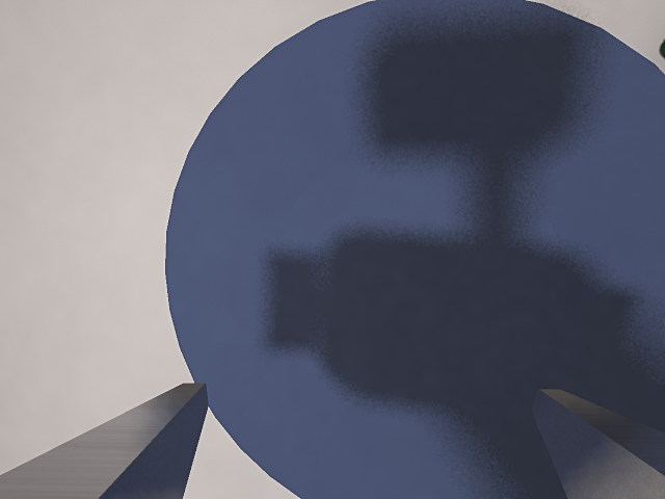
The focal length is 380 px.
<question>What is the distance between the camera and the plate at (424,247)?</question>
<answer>0.146 m</answer>
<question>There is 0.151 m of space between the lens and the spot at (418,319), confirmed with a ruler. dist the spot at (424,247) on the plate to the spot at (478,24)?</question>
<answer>0.075 m</answer>
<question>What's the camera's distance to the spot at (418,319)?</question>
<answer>0.151 m</answer>
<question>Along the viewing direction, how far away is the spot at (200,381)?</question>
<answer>0.165 m</answer>
